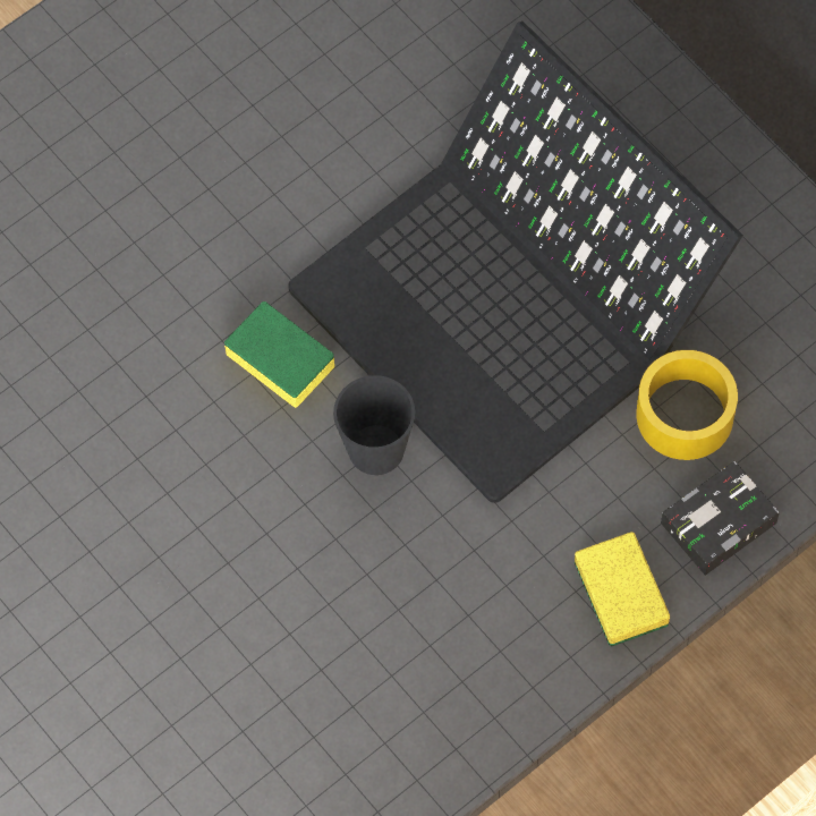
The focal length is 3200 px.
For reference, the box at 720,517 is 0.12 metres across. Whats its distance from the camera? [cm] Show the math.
True span = 12.0 cm (given)
Edges: (681, 545), (758, 489)
Span in the image = √((758 − 681)² + (545 − 489)²) = 95 px
Depth = focal length × true span / span in the image = 3200 × 12.0 / 95 = 404.2 cm
